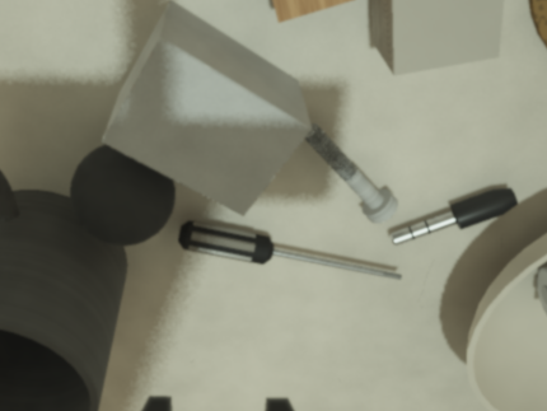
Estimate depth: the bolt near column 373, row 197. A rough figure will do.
26 centimetres.
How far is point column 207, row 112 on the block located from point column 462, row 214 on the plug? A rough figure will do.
13 centimetres.
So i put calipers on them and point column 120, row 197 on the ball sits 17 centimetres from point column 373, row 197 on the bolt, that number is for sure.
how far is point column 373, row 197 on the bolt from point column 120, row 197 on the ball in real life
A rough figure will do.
17 centimetres.
